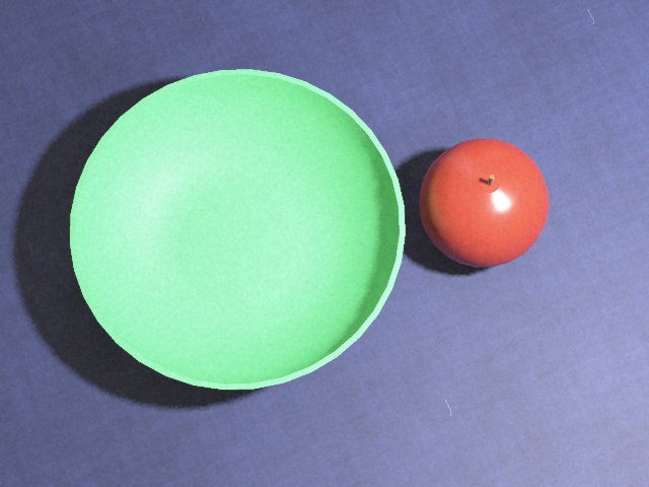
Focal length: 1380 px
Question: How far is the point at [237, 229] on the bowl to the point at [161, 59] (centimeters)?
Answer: 11.7 centimetres.

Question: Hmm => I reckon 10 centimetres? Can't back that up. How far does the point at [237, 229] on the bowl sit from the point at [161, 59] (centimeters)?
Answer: 11.7 centimetres.

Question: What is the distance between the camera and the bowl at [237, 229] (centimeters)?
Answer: 77.9 centimetres.

